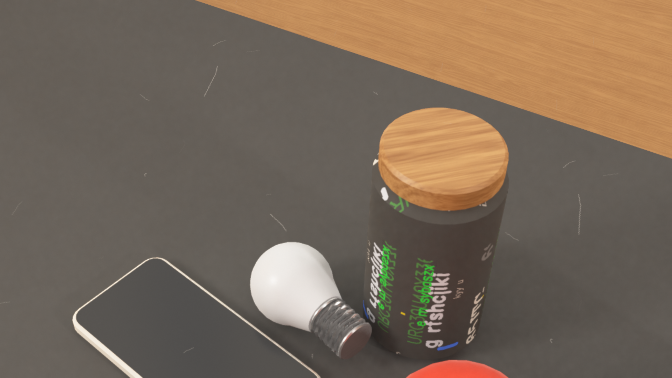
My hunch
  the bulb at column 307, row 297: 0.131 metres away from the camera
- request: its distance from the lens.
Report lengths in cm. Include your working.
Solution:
Physical size ≈ 7.7 cm
Edges: (256, 264), (371, 327)
Apparent size = √((371 - 256)² + (327 - 264)²) = 131 px
Focal length ≈ 960 px
Depth = focal length × physical size / apparent size = 960 × 7.7 / 131 = 56.4 cm
